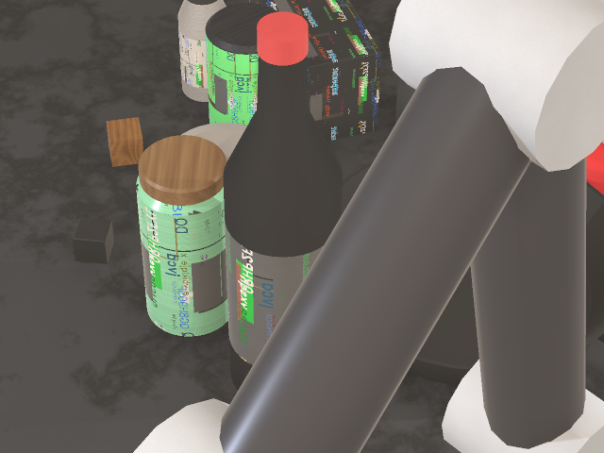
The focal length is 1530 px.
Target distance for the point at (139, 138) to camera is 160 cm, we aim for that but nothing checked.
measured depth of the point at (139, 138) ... 124.2 cm
